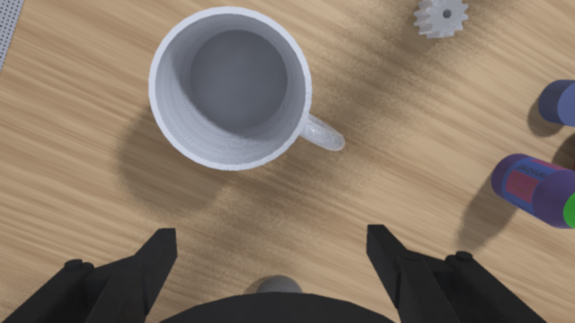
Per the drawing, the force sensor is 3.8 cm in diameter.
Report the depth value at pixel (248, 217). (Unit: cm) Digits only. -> 32.4
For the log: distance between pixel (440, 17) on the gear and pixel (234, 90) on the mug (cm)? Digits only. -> 15.6
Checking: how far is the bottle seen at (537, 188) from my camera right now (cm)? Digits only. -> 28.1
